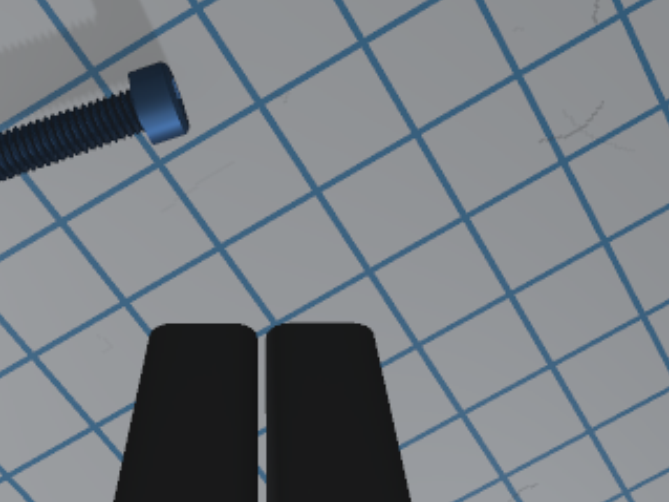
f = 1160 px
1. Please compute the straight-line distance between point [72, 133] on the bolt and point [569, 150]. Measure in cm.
8.8 centimeters
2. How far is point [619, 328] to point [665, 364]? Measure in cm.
1.5 centimeters
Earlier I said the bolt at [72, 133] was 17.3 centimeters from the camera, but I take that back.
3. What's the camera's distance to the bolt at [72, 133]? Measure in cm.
18 centimeters
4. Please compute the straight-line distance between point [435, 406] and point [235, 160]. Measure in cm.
6.9 centimeters
